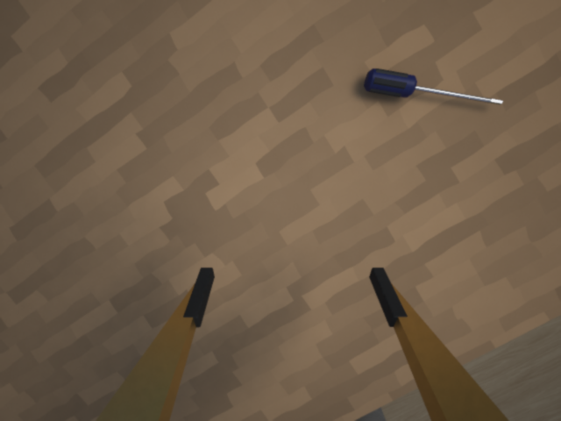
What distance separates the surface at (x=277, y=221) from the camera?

25.1 cm

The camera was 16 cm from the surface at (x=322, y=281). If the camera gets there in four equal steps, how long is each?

4 cm

